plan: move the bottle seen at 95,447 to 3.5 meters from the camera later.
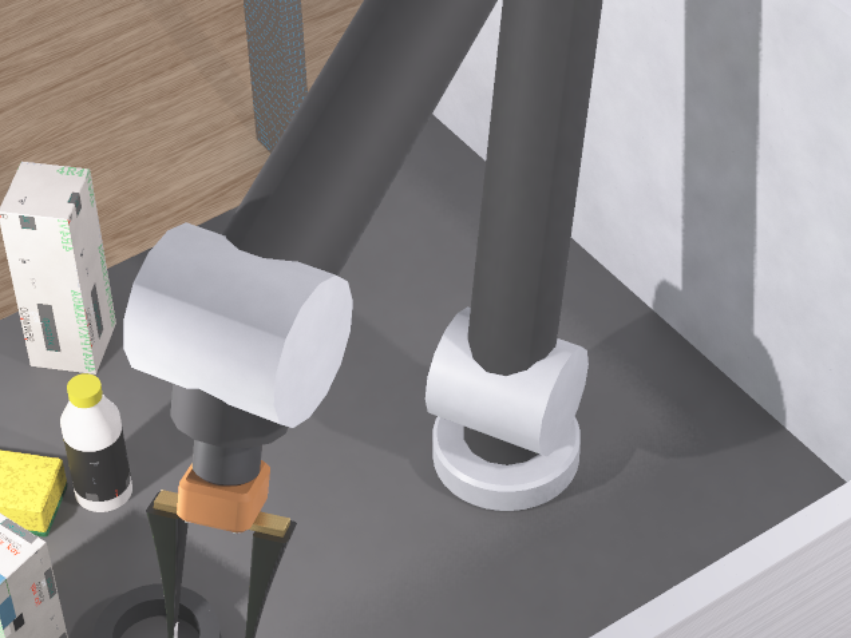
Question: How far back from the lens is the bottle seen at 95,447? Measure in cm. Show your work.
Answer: Real span ≈ 5.1 cm
Endpoints: (66, 448), (123, 437)
Span in pixels = √((123 - 66)² + (448 - 437)²) = 58 px
Focal length ≈ 2210 px
Depth = focal length × real span / span in pixels = 2210 × 5.1 / 58 = 194.3 cm
